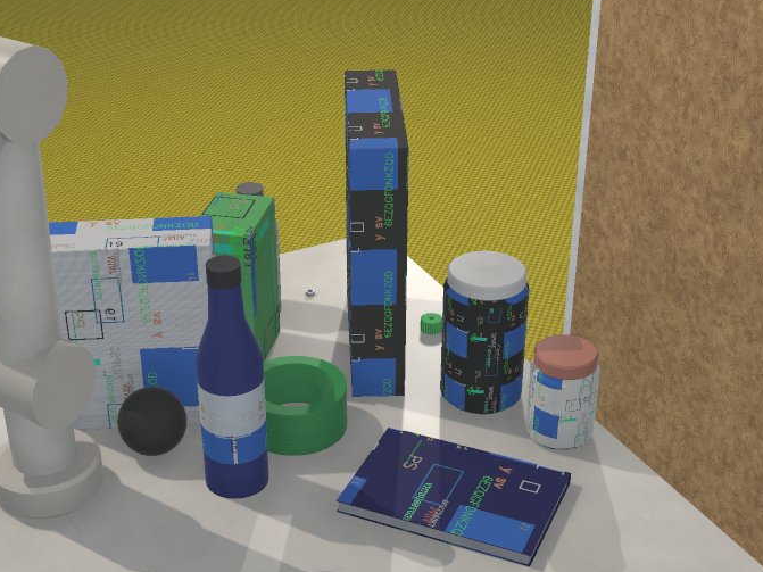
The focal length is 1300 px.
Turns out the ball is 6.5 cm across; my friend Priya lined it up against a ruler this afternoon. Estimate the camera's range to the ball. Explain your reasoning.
Actual size = 6.5 cm (from the question)
Edges: (117, 421), (187, 421)
Size in the image = 187 − 117 = 70 px
Depth = focal length × actual size / size in the image = 1300 × 6.5 / 70 = 120.7 cm
